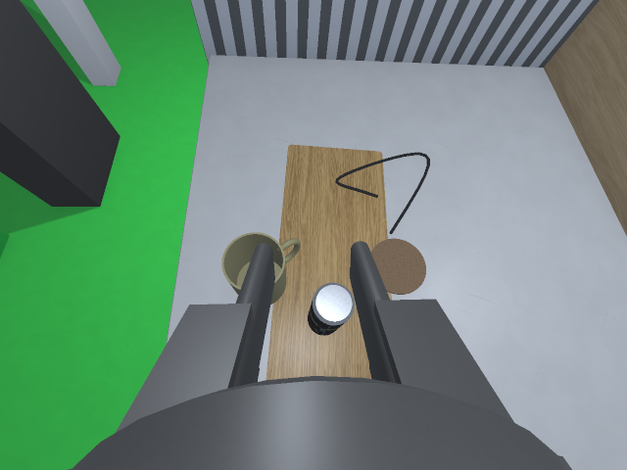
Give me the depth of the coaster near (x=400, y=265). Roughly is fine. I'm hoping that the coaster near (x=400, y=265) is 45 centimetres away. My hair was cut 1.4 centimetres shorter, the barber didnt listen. Around 54 centimetres.
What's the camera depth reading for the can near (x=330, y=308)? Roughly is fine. Around 37 centimetres.
